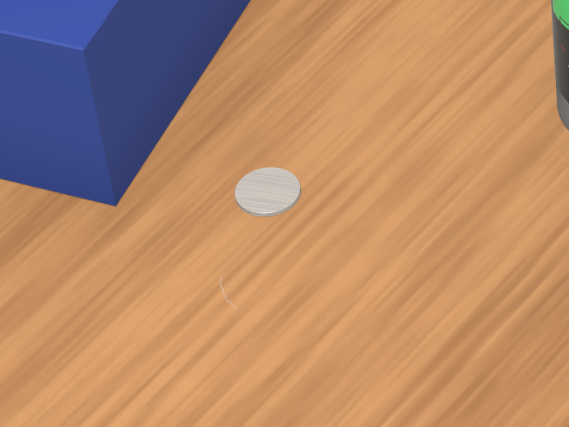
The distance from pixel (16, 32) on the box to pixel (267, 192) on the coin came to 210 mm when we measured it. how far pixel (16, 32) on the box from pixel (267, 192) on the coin 210 mm
